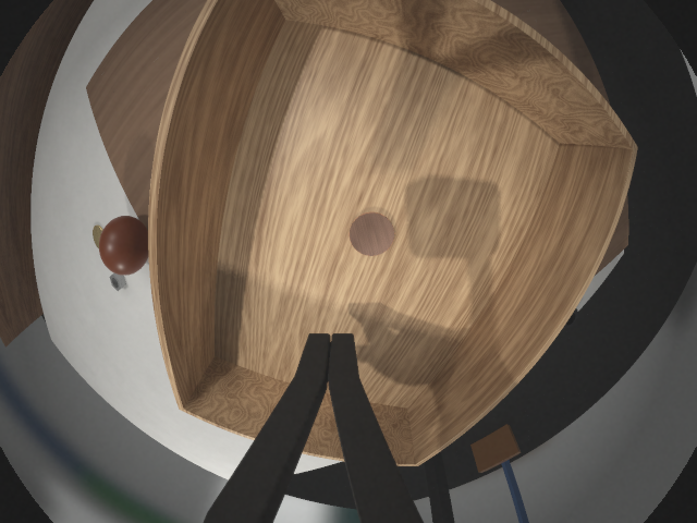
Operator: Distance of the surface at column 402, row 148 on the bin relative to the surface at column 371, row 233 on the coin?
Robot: 1.9 inches
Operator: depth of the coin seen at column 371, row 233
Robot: 5.3 inches
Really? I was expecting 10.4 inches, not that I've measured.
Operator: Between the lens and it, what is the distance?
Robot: 5.3 inches
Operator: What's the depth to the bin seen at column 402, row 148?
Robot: 4.6 inches
